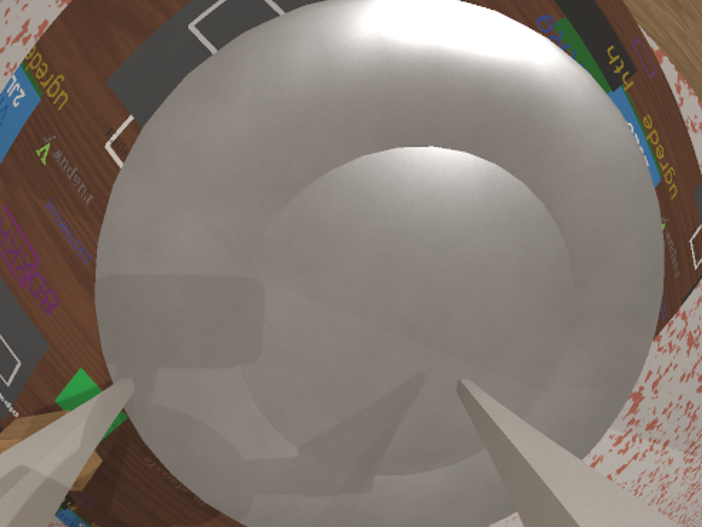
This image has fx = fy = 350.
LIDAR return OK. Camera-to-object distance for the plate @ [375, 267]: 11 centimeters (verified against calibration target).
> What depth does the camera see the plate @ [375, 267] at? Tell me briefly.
The range from the camera to the plate @ [375, 267] is 11 centimeters.
